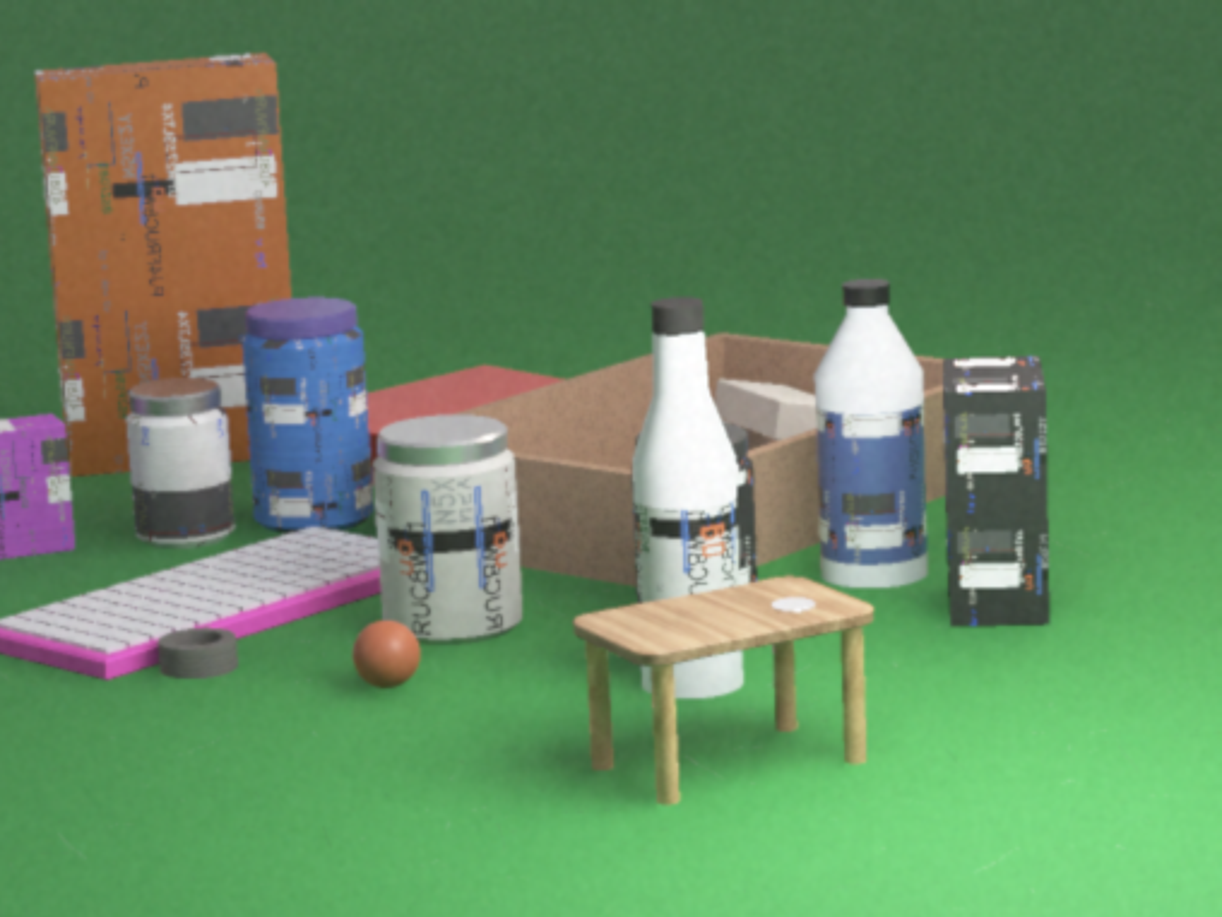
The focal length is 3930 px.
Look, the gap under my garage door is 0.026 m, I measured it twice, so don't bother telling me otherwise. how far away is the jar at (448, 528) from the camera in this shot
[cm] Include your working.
True size: about 8.7 cm
Edge pixels: (377, 534), (516, 525)
Size in pixels = sqrt((516 - 377)^2 + (534 - 525)^2) = 139 px
Depth = focal length * true size / size in pixels = 3930 * 8.7 / 139 = 246.0 cm
